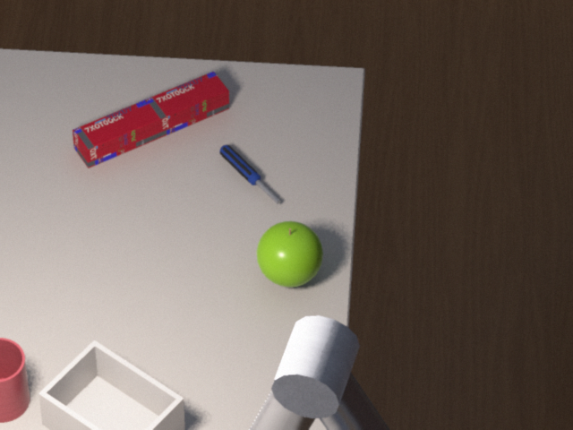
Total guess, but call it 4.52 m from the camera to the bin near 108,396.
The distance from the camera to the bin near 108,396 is 2.98 m.
